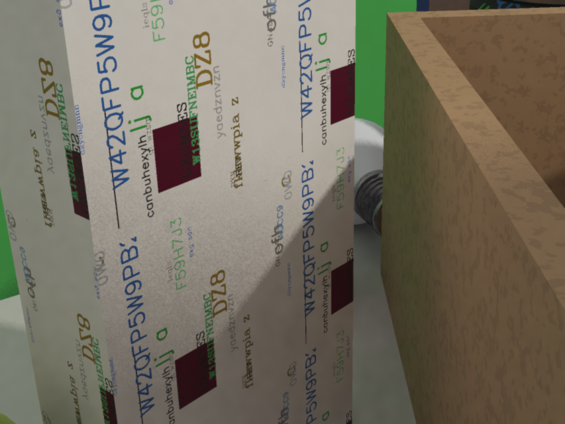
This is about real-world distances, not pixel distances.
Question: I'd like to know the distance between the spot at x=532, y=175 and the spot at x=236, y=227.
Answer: 7.6 centimetres

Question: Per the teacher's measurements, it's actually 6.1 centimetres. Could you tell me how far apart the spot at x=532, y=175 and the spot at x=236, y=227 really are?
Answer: 6.1 centimetres

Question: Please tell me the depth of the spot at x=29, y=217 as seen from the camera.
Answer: 16.2 centimetres

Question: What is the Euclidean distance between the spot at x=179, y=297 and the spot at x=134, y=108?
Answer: 4.1 centimetres

